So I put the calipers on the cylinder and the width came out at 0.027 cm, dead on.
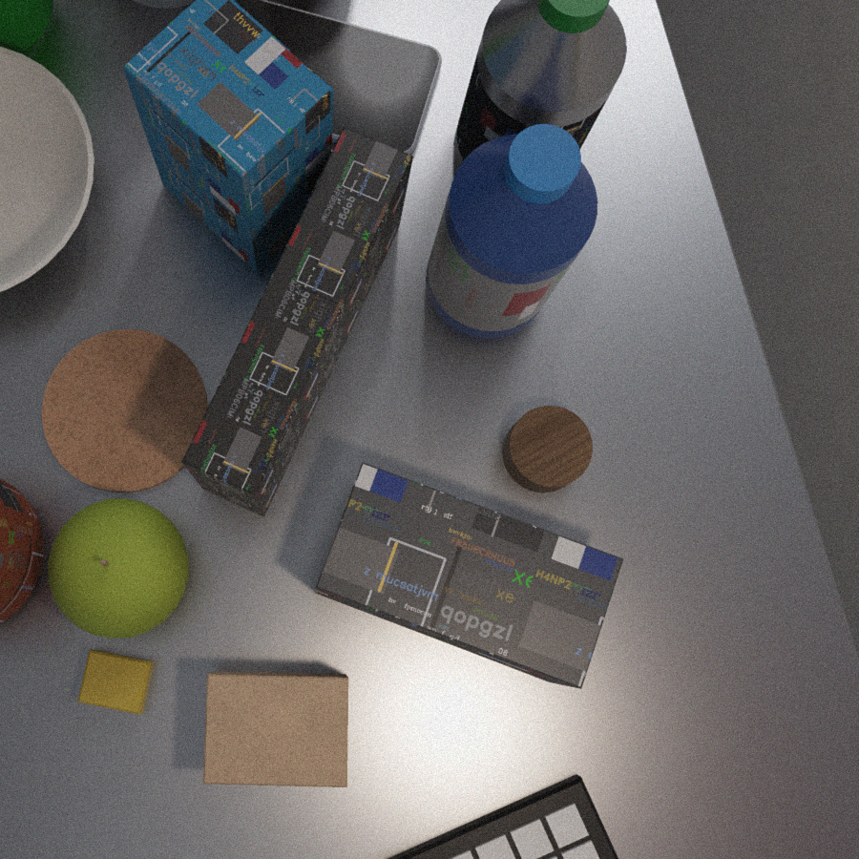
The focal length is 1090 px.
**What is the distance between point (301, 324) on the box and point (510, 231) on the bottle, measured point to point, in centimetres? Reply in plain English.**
I get 10.3 cm.

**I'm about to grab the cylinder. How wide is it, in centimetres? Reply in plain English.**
0.027 cm can't be right. It looks like about 4.7 cm.

